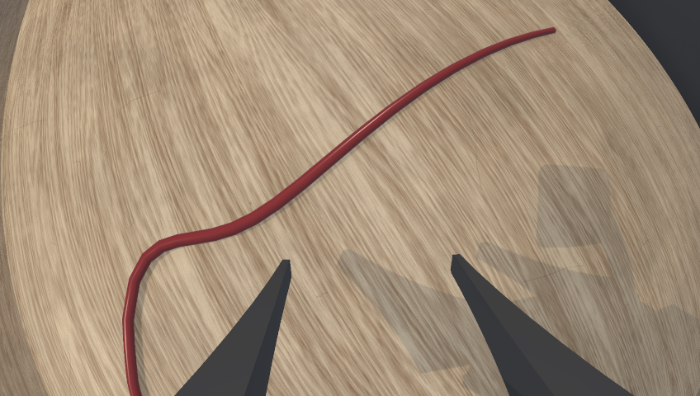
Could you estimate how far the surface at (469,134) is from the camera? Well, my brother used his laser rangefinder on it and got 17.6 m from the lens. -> Roughly 17.6 cm. The 17.6 m figure must have the wrong number or unit.
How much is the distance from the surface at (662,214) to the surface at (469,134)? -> roughly 21.9 cm
